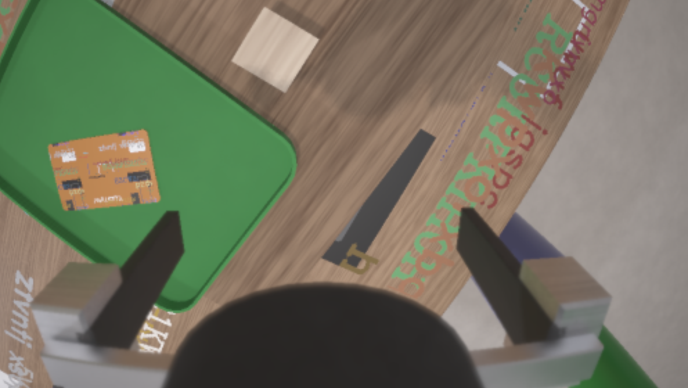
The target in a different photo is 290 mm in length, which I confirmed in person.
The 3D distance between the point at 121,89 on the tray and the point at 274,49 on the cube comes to 117 mm.
